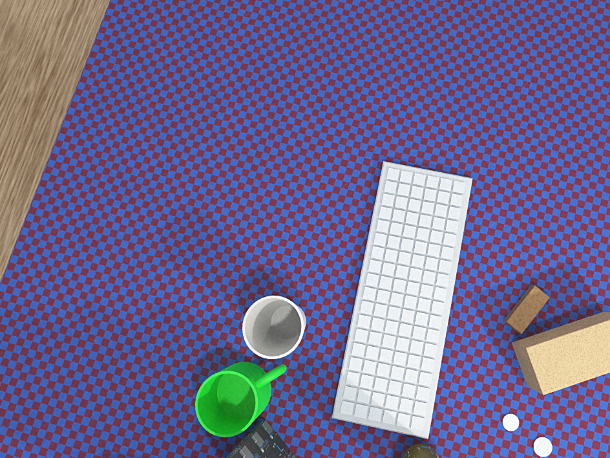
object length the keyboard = 36 cm
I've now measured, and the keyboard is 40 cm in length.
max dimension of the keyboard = 40 cm
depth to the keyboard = 80 cm
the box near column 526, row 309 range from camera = 78 cm
